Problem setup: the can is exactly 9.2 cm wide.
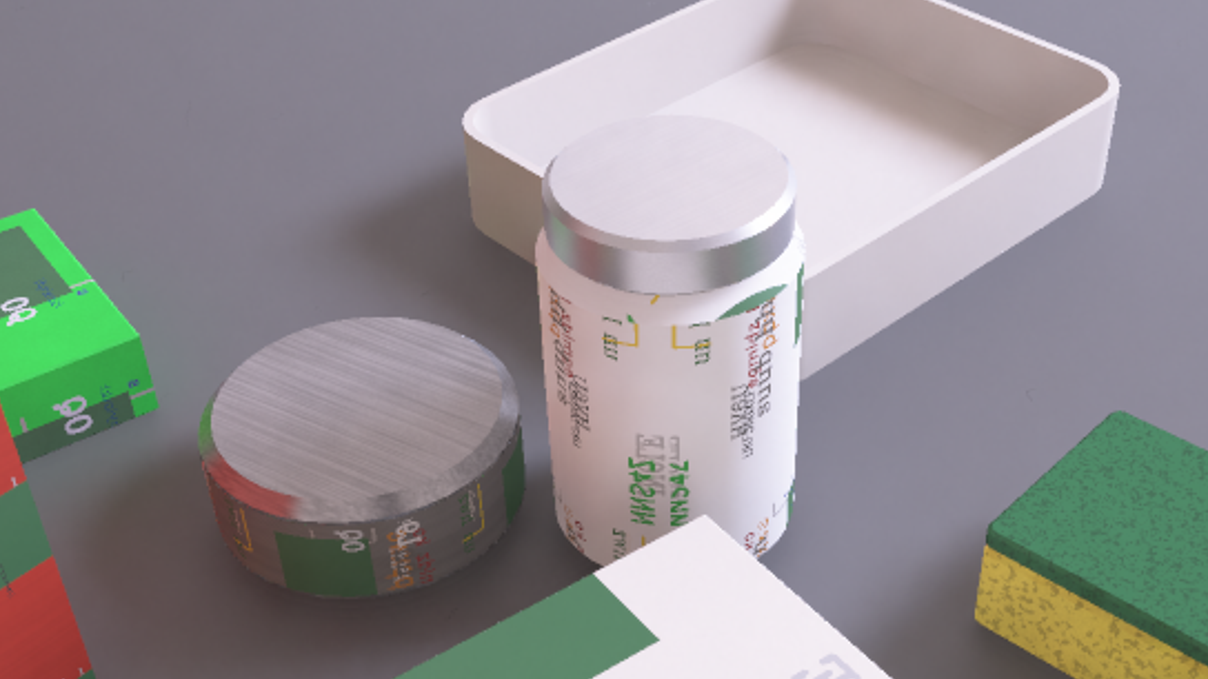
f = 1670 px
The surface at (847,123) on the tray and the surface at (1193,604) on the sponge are 32.2 cm apart.
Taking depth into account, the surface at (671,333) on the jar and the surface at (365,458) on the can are 10.9 cm apart.
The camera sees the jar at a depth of 43.4 cm.
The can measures 9.2 cm across.
